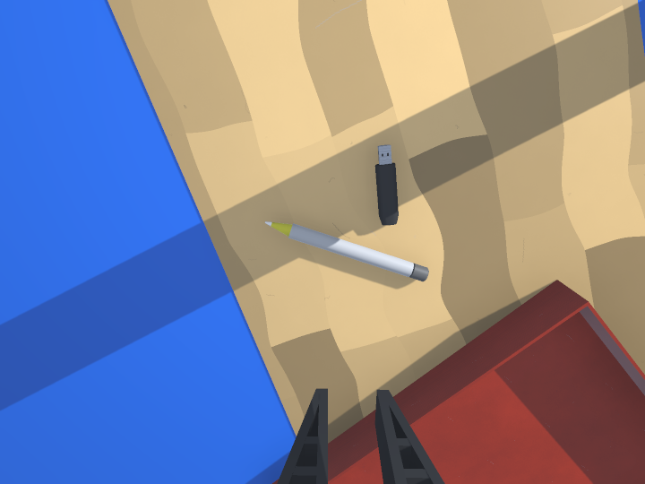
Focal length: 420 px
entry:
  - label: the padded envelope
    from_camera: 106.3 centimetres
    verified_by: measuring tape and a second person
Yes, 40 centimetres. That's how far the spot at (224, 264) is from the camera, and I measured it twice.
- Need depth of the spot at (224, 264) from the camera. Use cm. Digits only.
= 40
